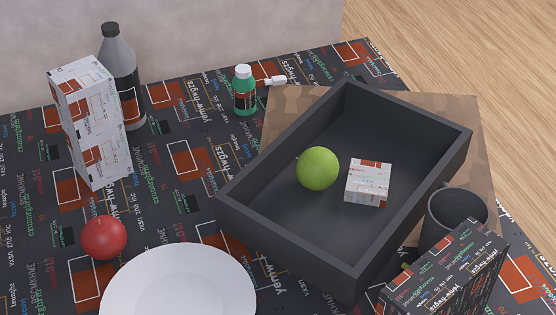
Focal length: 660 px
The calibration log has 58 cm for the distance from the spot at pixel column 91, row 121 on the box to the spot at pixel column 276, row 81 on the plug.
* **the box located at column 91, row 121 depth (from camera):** 144 cm
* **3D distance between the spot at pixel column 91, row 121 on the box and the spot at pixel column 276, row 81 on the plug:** 58 cm
